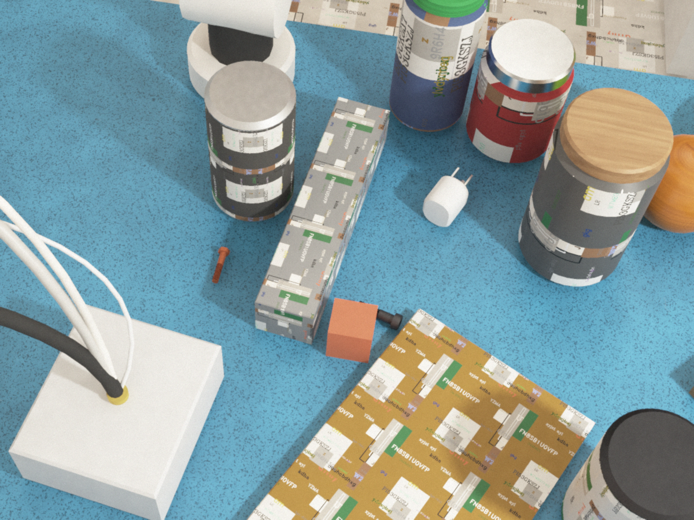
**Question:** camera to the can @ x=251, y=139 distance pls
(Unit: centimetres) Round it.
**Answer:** ~75 cm

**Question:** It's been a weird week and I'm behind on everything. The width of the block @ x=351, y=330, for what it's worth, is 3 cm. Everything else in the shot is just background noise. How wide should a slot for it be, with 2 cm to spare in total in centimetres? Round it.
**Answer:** 5 cm

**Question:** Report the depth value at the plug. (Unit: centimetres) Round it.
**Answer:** ~79 cm

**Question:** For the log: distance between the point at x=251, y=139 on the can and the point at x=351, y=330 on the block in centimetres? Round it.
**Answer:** ~15 cm

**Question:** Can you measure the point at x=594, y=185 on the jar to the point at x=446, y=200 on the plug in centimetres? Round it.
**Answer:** ~13 cm

